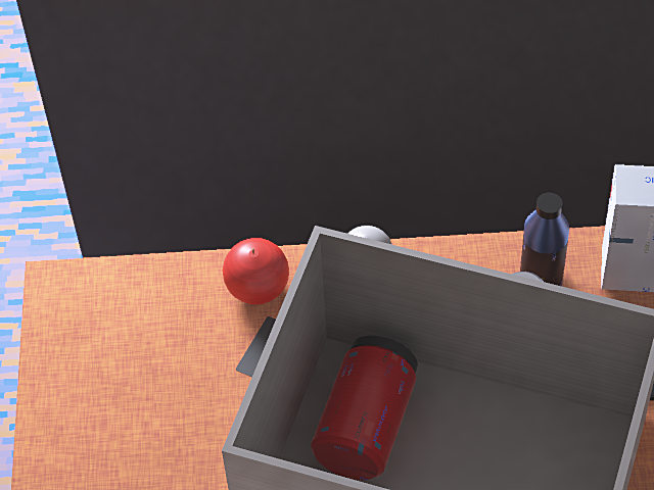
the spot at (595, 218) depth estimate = 2.8m
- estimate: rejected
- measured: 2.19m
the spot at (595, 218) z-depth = 2.19m
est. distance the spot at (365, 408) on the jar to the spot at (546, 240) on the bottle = 0.24m
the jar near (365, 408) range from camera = 1.54m
